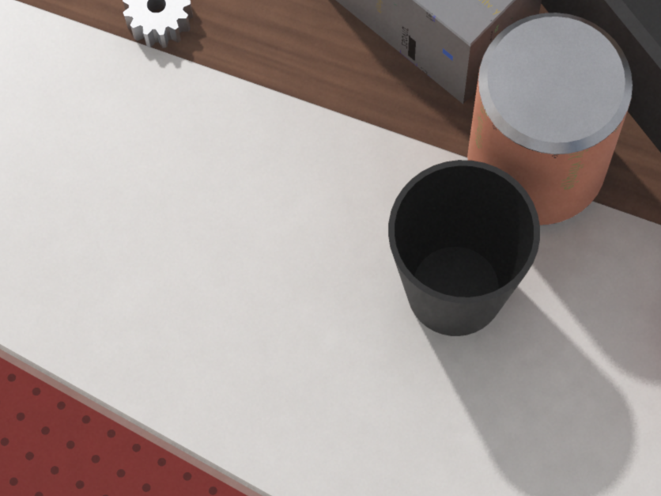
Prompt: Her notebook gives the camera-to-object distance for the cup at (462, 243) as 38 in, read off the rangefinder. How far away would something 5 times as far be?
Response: 190 in

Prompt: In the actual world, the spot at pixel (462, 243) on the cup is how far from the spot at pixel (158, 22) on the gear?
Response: about 7.9 in

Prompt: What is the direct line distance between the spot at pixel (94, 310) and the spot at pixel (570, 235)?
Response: about 9.9 in

